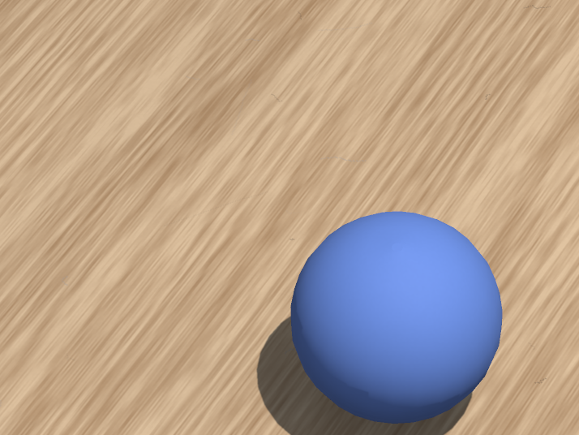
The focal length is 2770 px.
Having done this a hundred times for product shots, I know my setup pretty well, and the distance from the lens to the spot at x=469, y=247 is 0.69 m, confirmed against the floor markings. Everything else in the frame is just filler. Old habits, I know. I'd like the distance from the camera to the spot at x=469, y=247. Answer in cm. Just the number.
69
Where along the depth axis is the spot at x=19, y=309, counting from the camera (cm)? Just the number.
73.8
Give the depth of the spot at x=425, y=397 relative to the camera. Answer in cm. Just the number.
68.2
